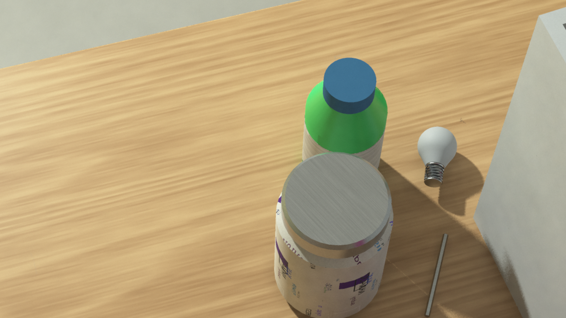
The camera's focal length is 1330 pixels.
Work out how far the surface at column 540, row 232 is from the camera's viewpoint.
72.9 cm
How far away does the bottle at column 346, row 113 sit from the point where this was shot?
75.9 cm
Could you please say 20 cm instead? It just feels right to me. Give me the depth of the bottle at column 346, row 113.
75.9 cm
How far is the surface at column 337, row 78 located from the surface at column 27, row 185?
21.9 cm
